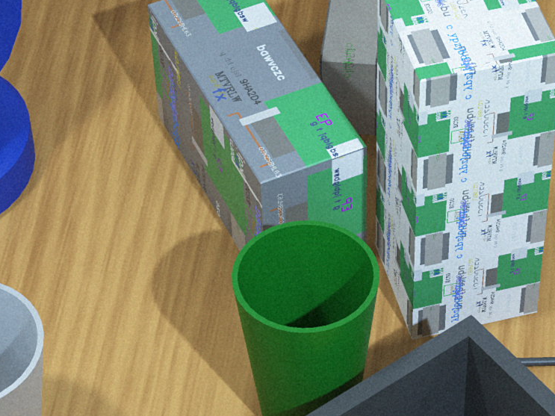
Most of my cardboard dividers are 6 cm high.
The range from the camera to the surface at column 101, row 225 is 121 cm.
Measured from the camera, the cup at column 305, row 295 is 109 cm away.
